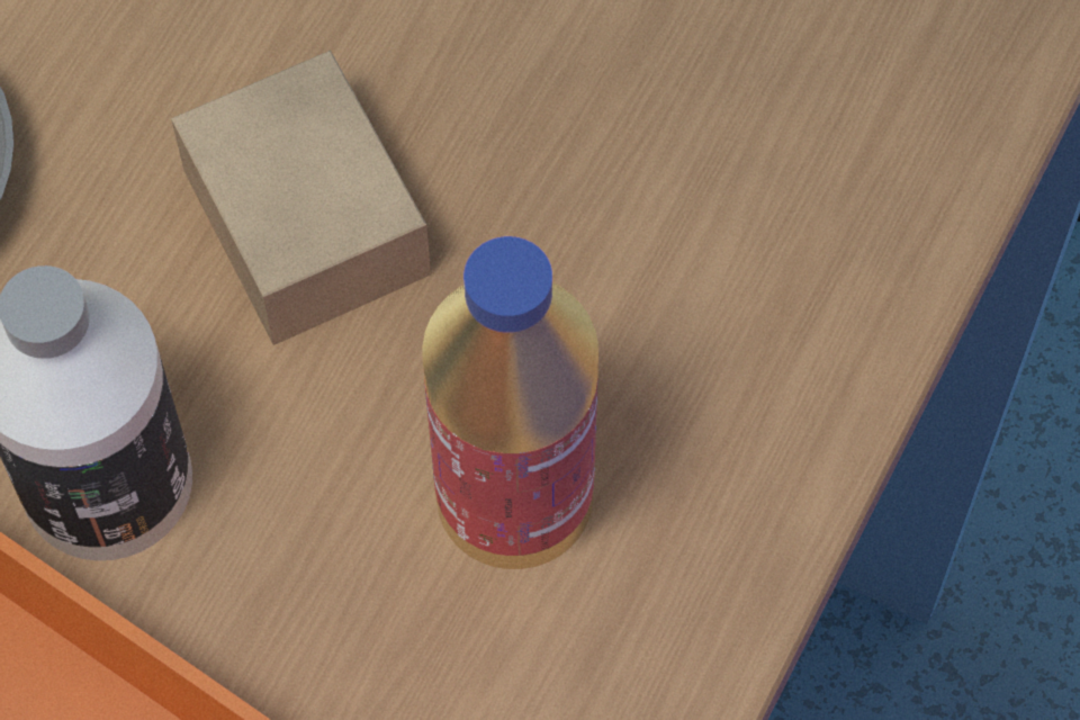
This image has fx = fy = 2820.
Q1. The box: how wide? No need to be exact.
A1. Approx. 8 cm.

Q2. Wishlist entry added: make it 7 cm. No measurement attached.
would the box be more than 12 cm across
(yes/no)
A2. No.

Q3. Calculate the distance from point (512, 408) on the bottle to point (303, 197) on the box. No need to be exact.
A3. Approx. 19 cm.

